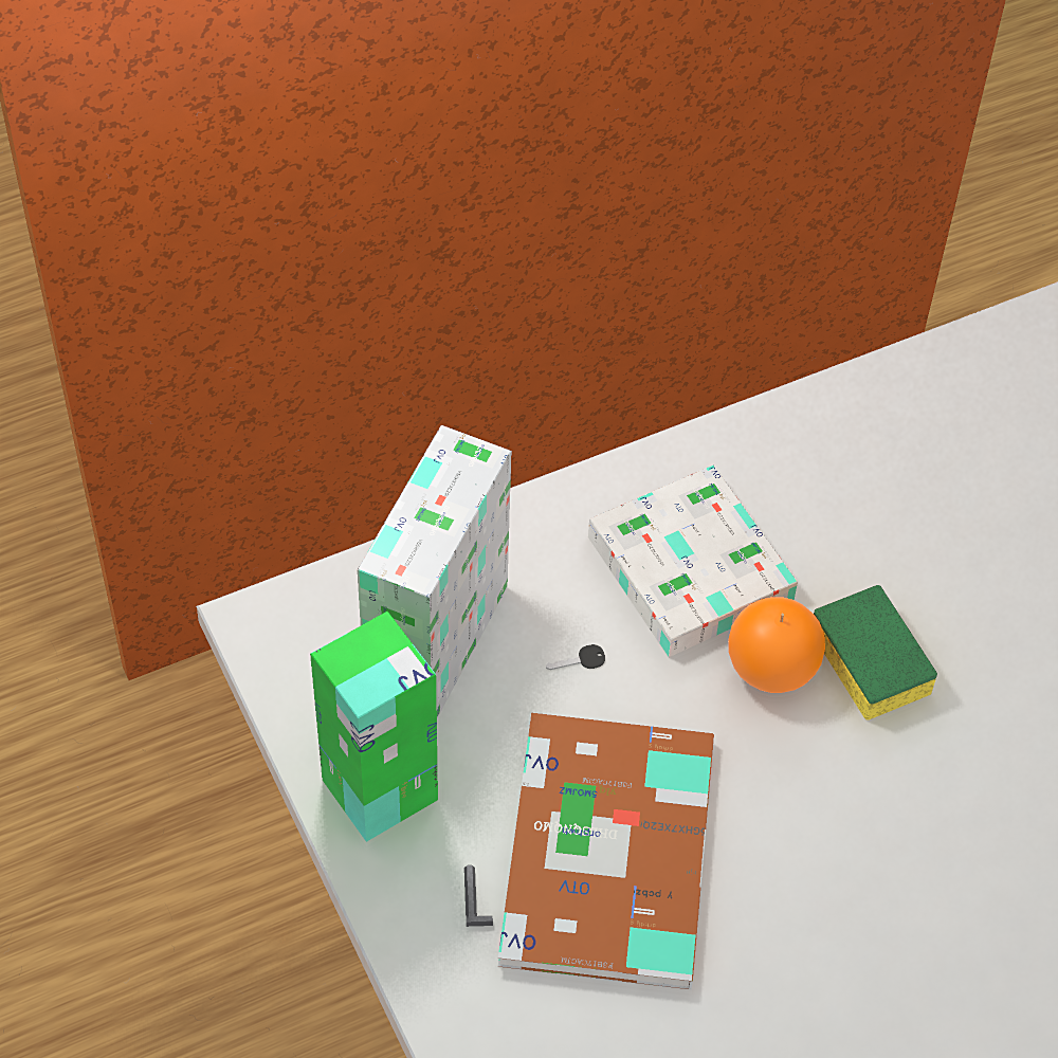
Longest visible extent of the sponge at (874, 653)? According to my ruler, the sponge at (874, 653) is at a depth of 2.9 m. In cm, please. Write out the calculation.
Distance from the camera ≈ 290.0 cm, as given
Edge pixels: (841, 599), (905, 703)
Span in pixels = √((905 - 841)² + (703 - 599)²) = 122 px
Focal length ≈ 2450 px
Actual span = distance from the camera · span in pixels / focal length = 290.0 · 122 / 2450 = 14.4 cm
